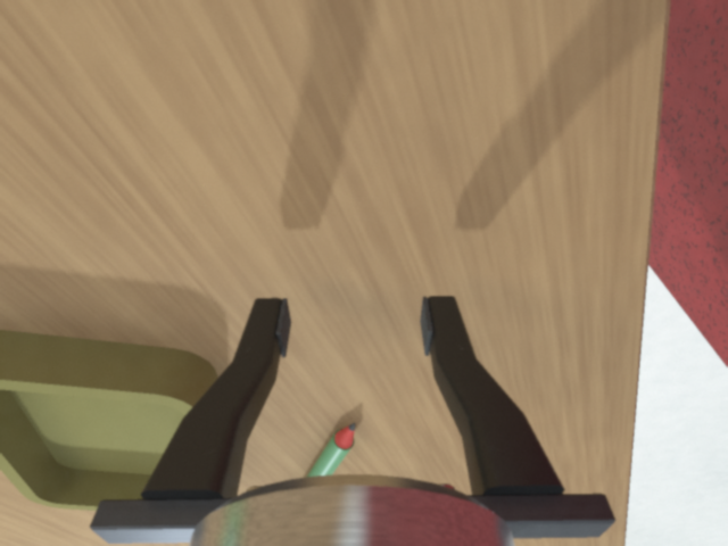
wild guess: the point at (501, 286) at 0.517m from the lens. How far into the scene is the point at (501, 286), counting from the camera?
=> Approx. 0.156m.
